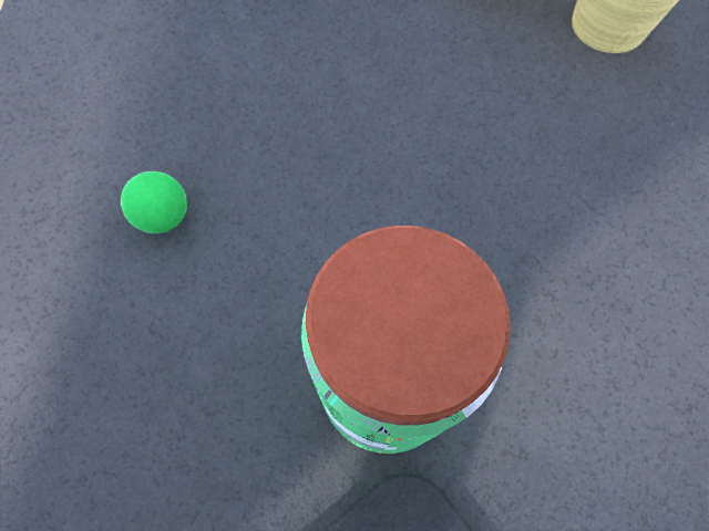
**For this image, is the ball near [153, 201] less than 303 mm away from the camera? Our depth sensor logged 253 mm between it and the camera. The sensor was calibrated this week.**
Yes

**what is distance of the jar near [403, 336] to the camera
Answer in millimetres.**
141

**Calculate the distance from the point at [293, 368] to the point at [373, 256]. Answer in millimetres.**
119

